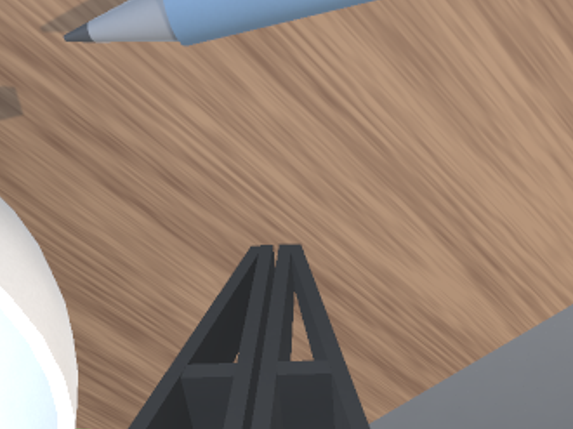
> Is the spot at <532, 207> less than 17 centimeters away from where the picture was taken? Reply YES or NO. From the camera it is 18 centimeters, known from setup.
NO
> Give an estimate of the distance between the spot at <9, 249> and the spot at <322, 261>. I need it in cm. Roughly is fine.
I get 9 centimeters.
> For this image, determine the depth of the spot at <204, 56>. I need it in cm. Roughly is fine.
15 centimeters from the camera.
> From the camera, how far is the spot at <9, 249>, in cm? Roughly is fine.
The camera is 13 centimeters from the spot at <9, 249>.
